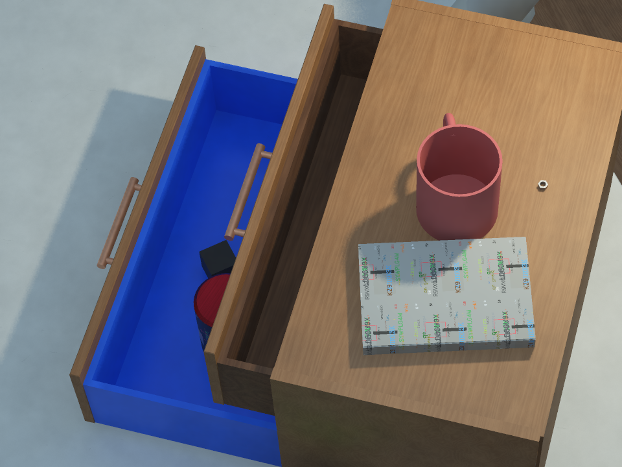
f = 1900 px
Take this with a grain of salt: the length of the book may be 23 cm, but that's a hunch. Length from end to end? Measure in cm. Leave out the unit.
18
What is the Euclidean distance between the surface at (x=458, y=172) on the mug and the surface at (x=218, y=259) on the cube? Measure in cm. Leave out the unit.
38
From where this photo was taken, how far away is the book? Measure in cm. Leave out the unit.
200
